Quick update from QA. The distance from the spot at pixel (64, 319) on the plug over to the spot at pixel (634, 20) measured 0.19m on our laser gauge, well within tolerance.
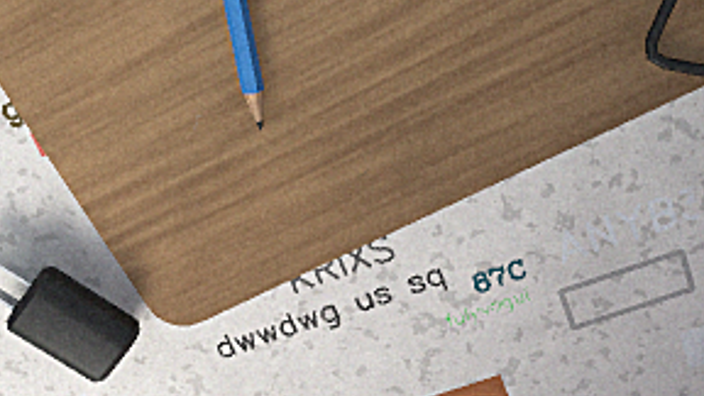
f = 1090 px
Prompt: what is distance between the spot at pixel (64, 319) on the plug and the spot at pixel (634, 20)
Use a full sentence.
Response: Taking depth into account, the spot at pixel (64, 319) on the plug and the spot at pixel (634, 20) are 0.19m apart.

